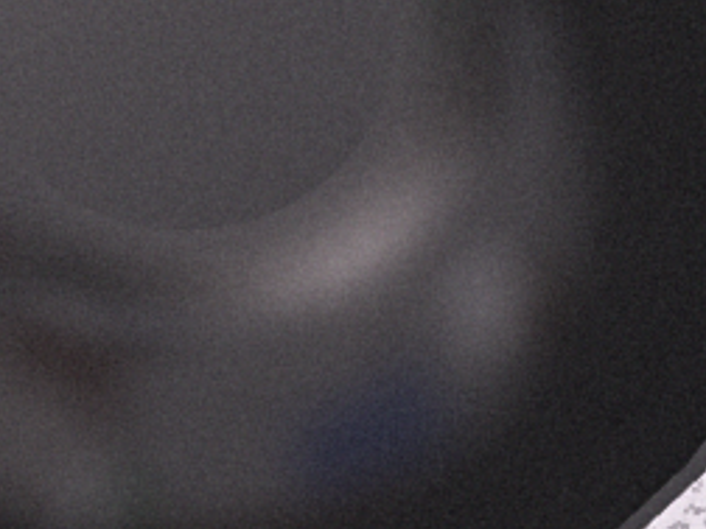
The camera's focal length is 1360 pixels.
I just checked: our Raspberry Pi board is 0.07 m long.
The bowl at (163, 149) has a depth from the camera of 0.214 m.
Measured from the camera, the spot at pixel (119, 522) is 0.216 m away.
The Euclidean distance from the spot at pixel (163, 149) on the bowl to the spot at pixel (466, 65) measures 0.049 m.
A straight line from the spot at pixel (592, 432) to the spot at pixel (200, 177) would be 0.072 m long.
